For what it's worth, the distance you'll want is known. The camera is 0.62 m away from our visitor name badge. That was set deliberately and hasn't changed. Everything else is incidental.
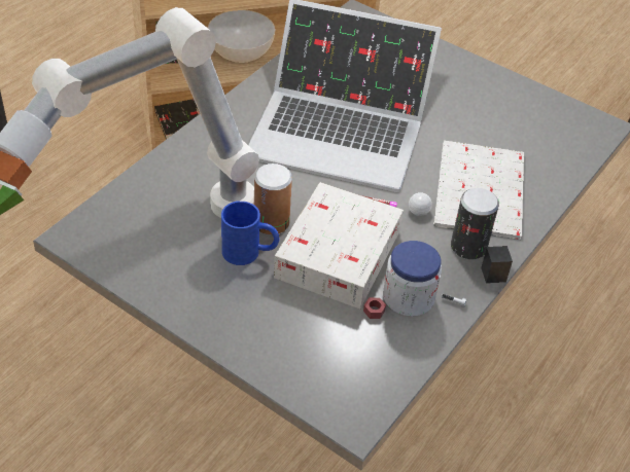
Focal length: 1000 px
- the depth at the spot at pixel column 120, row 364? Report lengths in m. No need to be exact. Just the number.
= 2.5
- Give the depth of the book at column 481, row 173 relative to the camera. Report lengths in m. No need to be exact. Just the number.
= 1.9
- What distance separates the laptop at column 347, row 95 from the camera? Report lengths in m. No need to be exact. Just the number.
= 2
